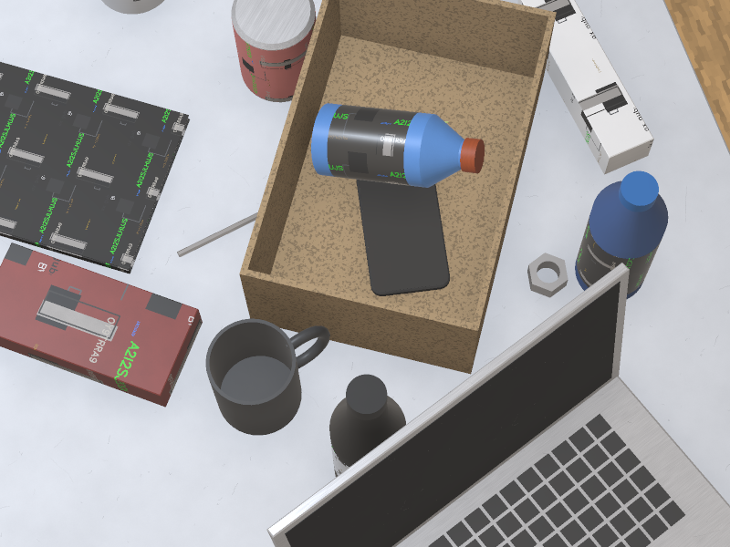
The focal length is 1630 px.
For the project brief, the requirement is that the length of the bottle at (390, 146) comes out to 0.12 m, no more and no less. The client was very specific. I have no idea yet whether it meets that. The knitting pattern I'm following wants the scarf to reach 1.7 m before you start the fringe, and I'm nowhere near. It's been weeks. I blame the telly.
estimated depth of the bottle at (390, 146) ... 1.41 m.
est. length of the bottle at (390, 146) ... 0.15 m.
